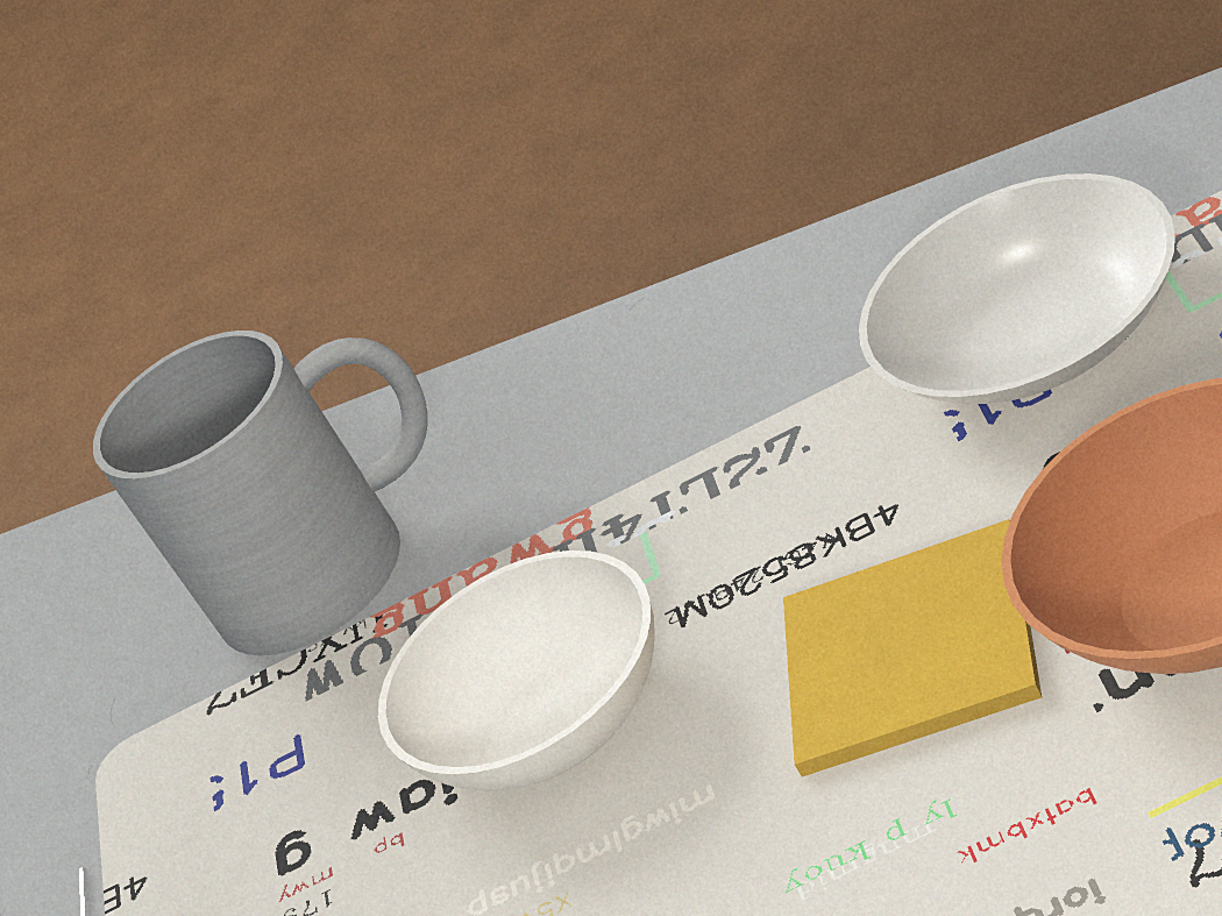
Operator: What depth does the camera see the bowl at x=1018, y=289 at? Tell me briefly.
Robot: The distance from the camera to the bowl at x=1018, y=289 is 111.7 centimetres.
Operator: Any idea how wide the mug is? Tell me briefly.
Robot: The physical width of the mug comes out to 11.4 centimetres.
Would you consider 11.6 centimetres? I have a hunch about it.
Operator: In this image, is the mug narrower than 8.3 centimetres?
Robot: No
